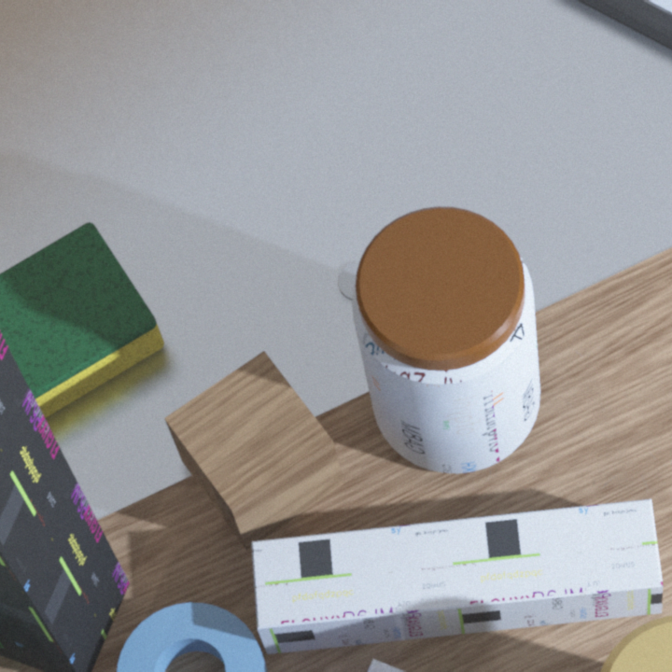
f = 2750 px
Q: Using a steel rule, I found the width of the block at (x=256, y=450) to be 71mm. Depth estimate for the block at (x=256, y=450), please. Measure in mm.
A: 1441mm
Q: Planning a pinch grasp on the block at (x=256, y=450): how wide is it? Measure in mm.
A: 71mm
